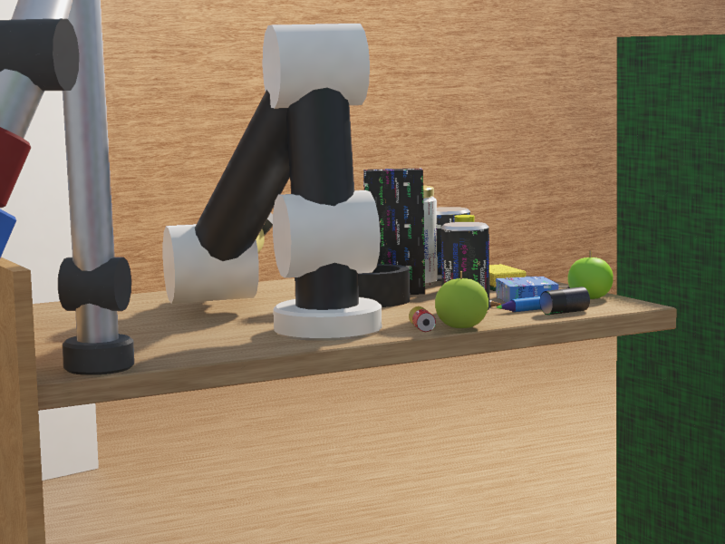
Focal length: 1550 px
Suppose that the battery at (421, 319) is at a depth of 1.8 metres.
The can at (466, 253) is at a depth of 1.9 metres.
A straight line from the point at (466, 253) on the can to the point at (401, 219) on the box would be 0.2 metres long.
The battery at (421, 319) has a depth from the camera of 1.8 metres.
